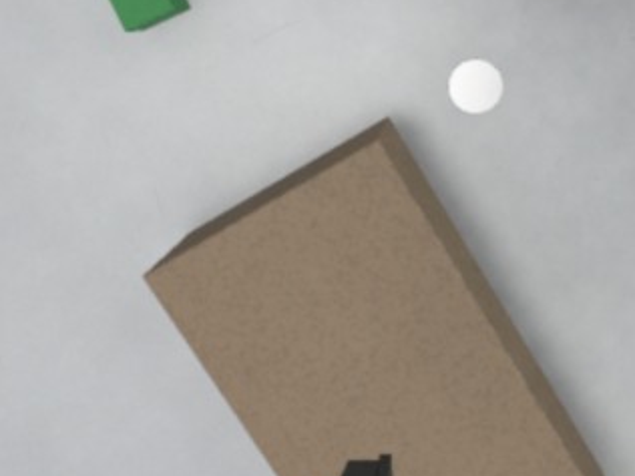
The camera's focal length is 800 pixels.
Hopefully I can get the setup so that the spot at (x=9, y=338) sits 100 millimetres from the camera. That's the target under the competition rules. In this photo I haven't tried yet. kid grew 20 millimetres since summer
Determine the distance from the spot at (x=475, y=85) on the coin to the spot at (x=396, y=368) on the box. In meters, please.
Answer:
Approx. 0.137 metres.
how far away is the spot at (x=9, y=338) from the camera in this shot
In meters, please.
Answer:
Approx. 0.452 metres.
